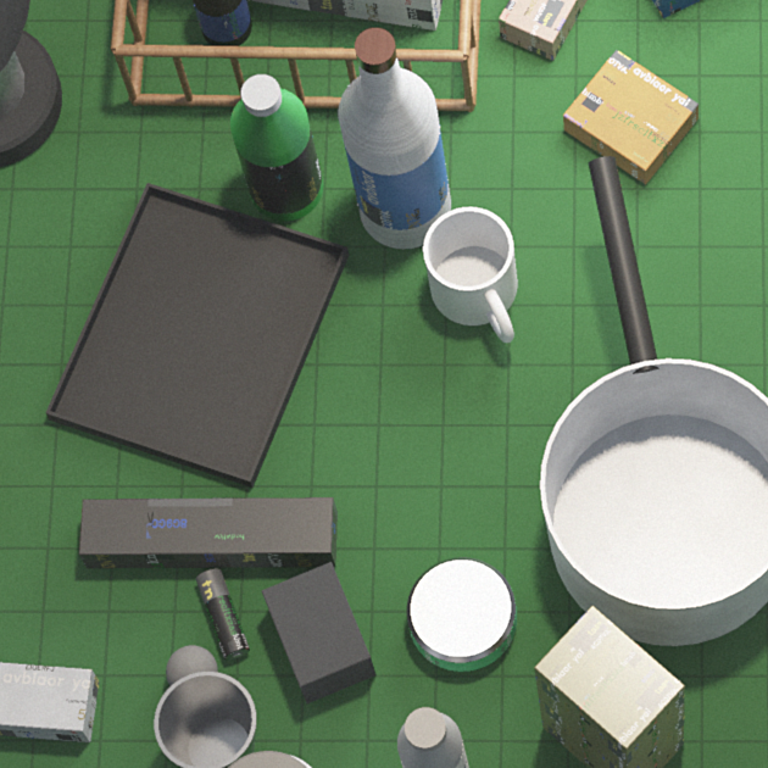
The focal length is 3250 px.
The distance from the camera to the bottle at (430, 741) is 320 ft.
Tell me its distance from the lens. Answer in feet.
Roughly 7.8 ft. The 320 ft figure must have the wrong number or unit.

